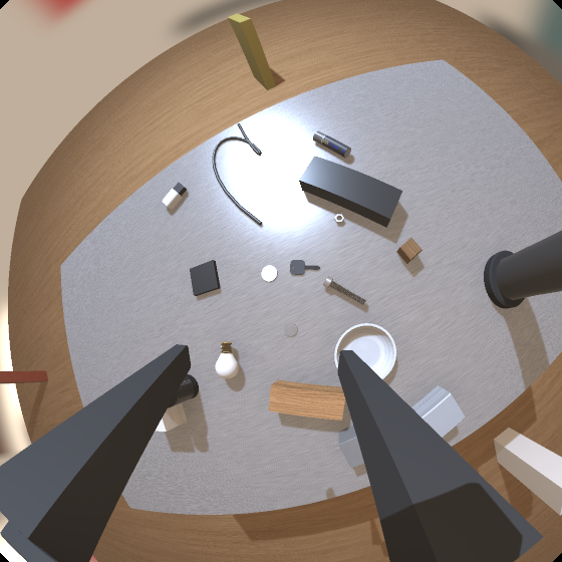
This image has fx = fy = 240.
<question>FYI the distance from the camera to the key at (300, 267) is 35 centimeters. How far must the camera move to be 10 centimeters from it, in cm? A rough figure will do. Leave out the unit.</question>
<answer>25</answer>
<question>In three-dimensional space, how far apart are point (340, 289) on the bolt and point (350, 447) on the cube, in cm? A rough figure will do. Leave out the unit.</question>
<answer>21</answer>
